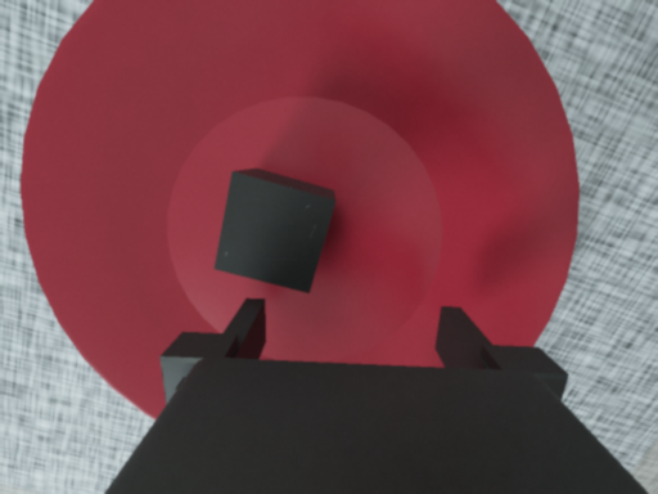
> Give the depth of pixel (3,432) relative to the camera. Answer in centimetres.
19.5cm
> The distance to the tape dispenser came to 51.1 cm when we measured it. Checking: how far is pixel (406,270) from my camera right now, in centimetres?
15.9cm
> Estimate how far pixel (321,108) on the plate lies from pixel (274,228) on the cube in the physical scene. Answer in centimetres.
6.3cm
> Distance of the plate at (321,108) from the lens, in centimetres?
13.7cm
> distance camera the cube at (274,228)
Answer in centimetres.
11.3cm
